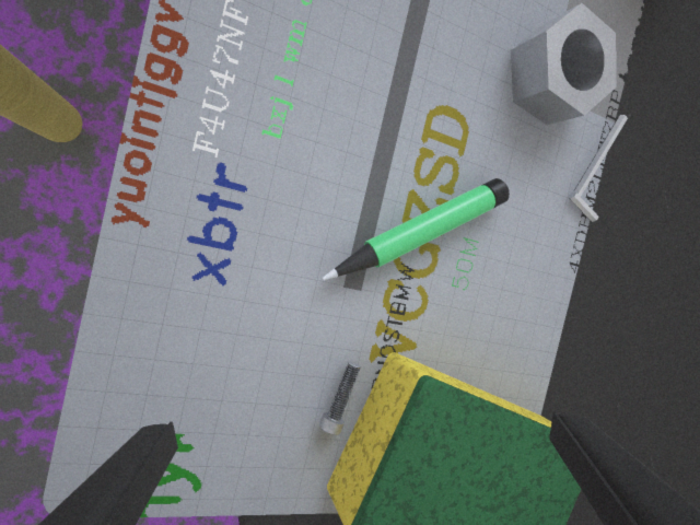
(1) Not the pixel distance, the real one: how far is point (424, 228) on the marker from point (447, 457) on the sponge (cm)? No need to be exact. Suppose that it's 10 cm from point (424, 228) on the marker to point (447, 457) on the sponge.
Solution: 10 cm
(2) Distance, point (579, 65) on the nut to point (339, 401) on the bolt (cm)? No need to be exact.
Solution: 21 cm
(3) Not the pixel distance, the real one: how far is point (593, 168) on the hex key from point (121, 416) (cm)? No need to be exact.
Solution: 26 cm
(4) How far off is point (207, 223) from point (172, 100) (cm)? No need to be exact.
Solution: 5 cm
